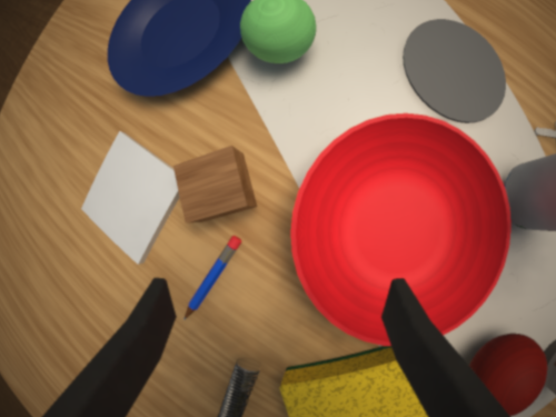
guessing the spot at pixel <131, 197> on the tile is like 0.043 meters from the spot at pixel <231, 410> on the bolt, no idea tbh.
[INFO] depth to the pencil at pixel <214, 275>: 0.221 meters
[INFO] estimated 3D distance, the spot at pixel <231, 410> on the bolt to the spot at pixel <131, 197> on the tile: 0.196 meters
